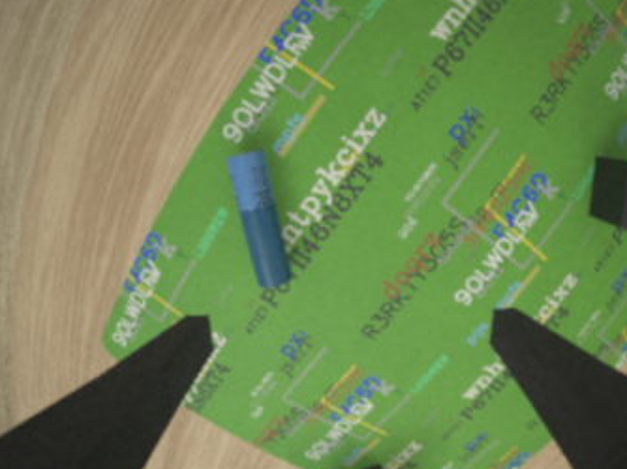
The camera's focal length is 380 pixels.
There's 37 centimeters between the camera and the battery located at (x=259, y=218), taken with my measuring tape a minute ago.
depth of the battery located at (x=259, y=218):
37 centimeters
